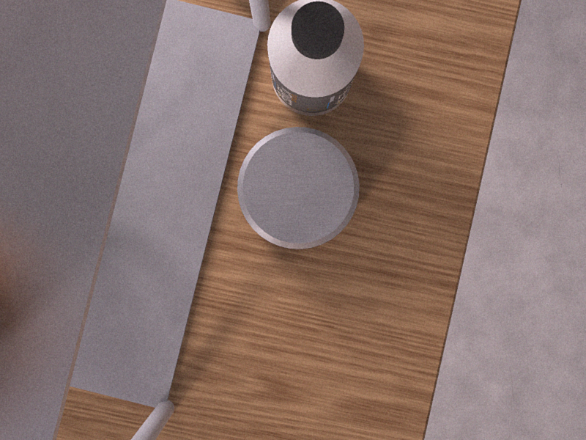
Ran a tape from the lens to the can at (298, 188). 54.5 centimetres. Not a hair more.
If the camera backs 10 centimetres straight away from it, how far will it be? 64.5 centimetres
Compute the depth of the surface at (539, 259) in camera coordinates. 140.6 centimetres
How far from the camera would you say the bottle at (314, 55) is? 44.5 centimetres
